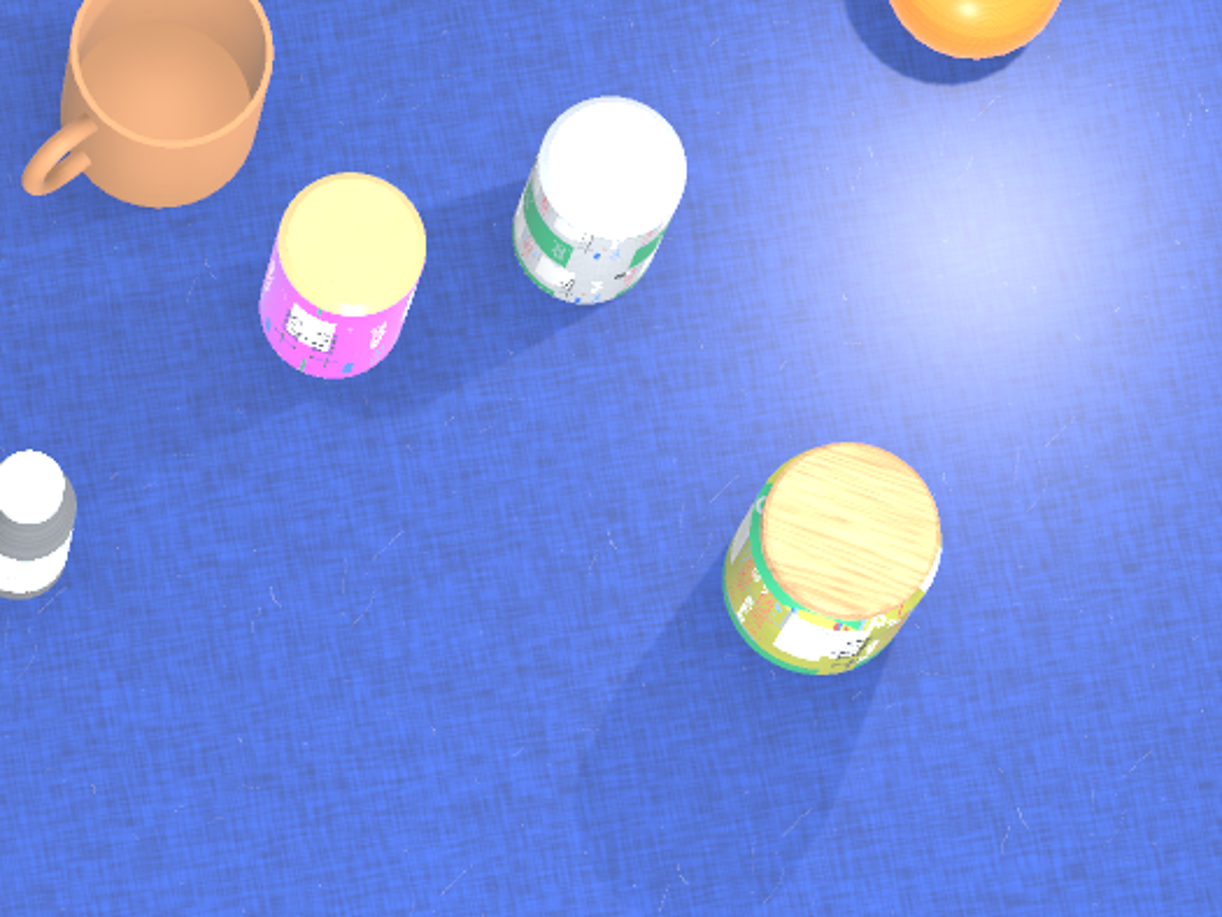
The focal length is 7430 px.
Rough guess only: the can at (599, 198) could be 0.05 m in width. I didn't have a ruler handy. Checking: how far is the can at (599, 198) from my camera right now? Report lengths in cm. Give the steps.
Real size ~ 6.4 cm
Endpoints: (532, 173), (666, 227)
Apparent size = sqrt((666 - 532)**2 + (227 - 173)**2) = 144 px
Depth = focal length * real size / apparent size = 7430 * 6.4 / 144 = 330.2 cm
